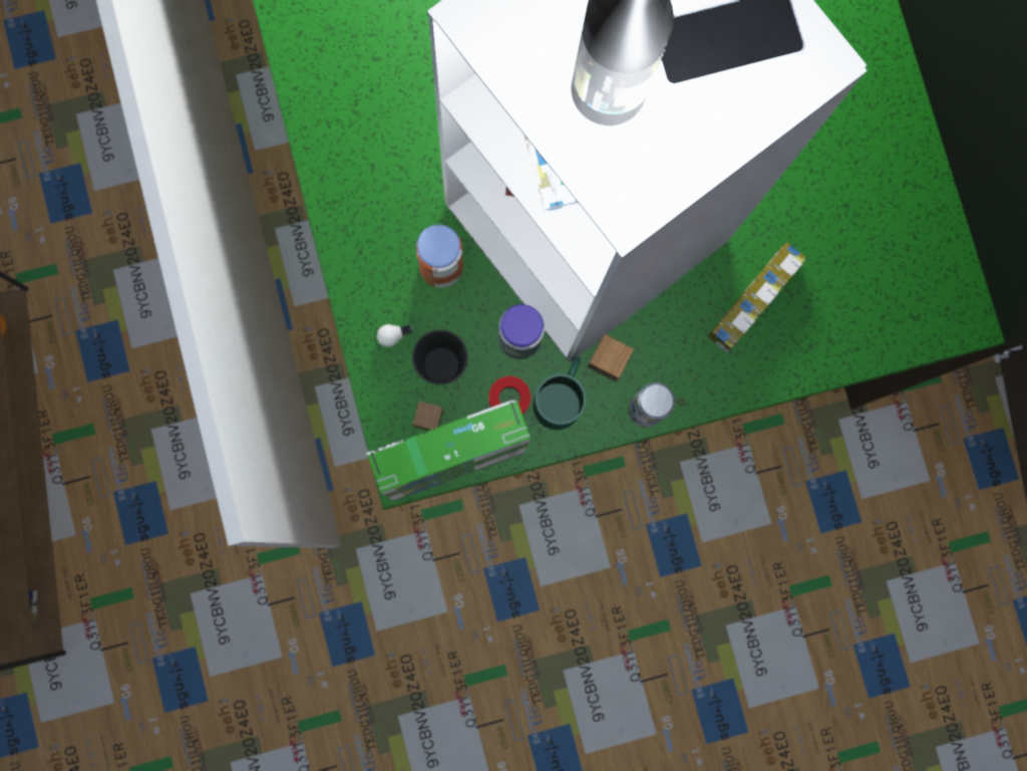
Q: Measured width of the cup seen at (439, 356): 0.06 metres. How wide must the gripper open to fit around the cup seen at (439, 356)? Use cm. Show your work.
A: Physical size: about 6.0 cm (as stated)
So the width is 6.0 cm.
